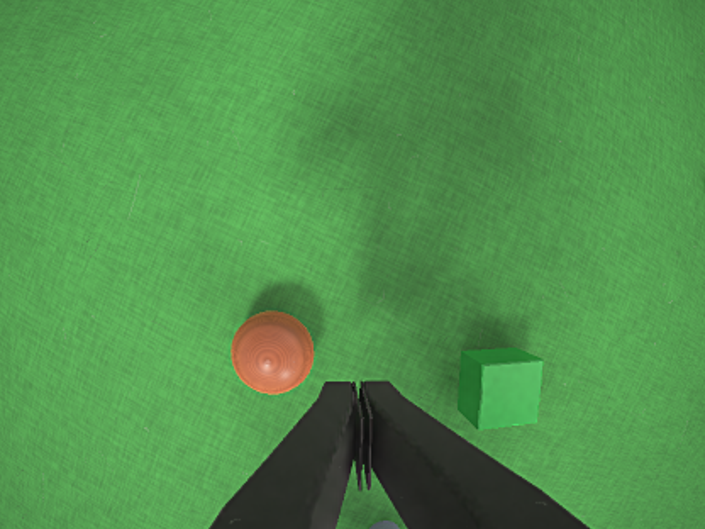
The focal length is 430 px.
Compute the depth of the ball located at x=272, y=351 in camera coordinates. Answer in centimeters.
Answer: approx. 17 cm
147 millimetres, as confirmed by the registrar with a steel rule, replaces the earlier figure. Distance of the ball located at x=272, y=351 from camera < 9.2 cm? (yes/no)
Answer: no
